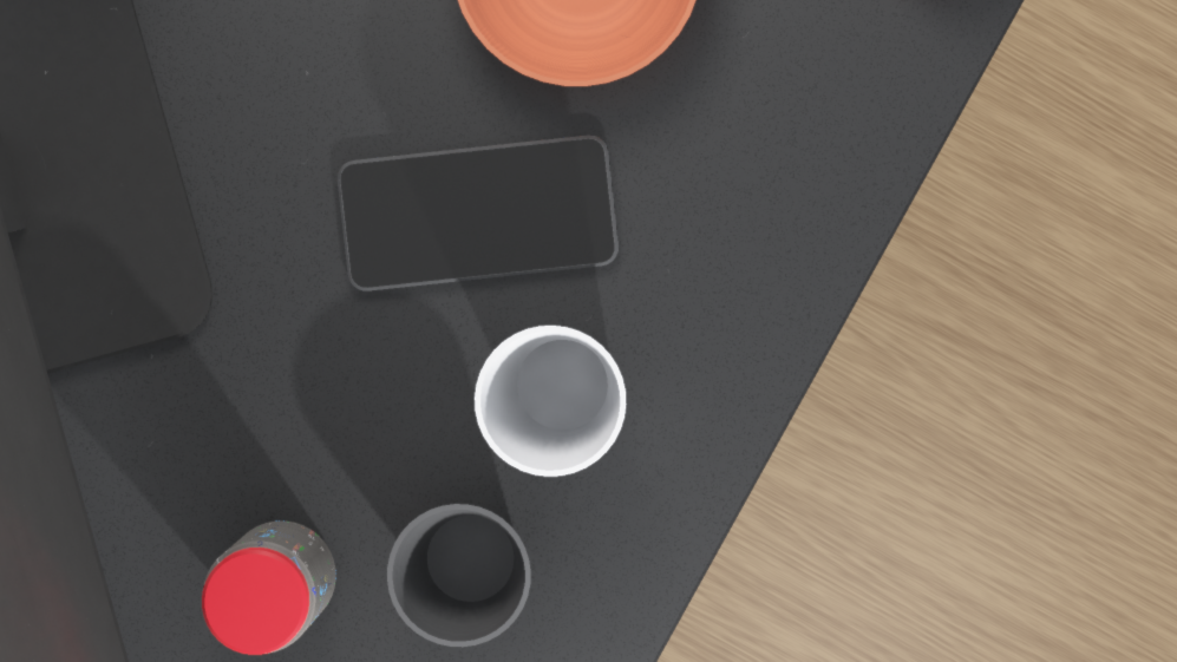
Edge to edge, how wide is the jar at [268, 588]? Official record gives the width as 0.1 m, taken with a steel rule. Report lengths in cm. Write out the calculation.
Real size = 10.0 cm, as given
Answer: 10.0 cm
